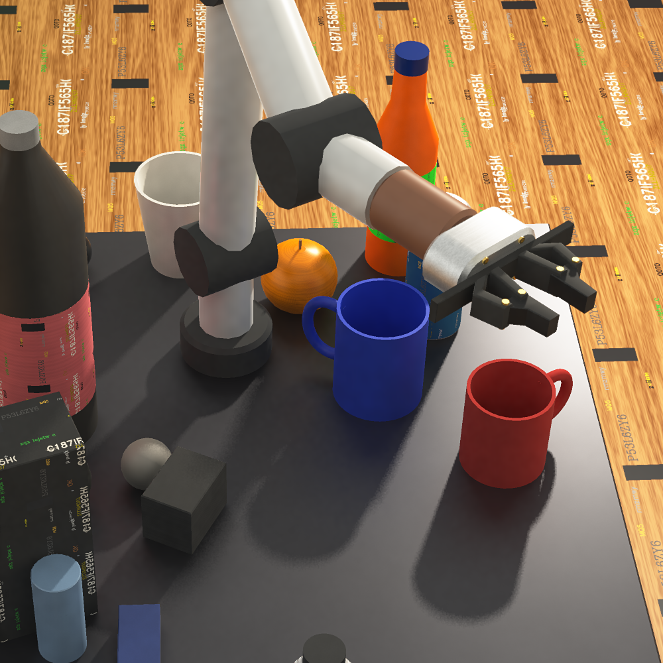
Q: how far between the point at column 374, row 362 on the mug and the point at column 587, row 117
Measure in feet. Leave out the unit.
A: 5.1
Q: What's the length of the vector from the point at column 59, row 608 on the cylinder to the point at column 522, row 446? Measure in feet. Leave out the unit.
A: 1.3
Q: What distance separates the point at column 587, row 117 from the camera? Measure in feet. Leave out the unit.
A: 9.9
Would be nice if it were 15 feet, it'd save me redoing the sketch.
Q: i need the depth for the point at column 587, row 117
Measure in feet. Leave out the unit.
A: 9.9
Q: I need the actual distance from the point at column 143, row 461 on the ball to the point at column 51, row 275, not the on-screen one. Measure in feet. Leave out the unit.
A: 0.6
